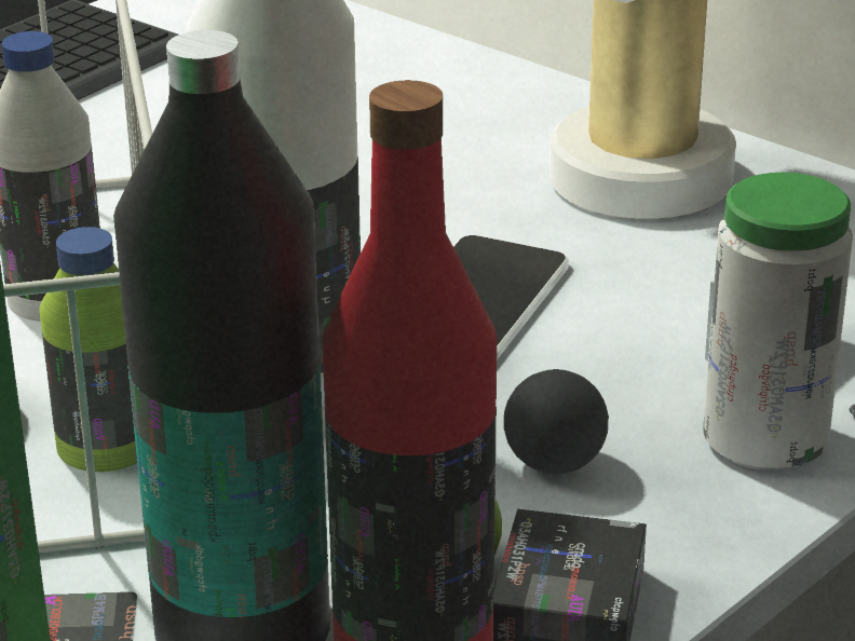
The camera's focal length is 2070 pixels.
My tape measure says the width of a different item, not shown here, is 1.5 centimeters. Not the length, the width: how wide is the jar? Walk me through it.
Distance from the camera ≈ 108.9 cm
Edges: (711, 316), (843, 326)
Apparent span = √((843 − 711)² + (326 − 316)²) = 132 px
Physical span = distance from the camera × apparent span ÷ focal length = 108.9 × 132 ÷ 2070 = 6.9 cm
